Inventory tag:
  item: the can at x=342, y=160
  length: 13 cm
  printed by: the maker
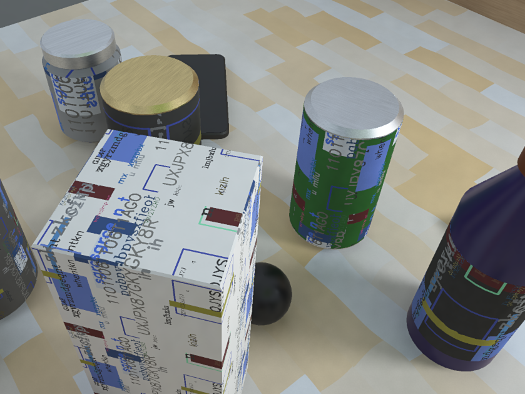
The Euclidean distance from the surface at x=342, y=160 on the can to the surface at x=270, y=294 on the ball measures 10 cm.
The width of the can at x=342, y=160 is 6.2 cm.
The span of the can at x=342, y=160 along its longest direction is 13 cm.
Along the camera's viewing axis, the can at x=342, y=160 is 34.1 cm out.
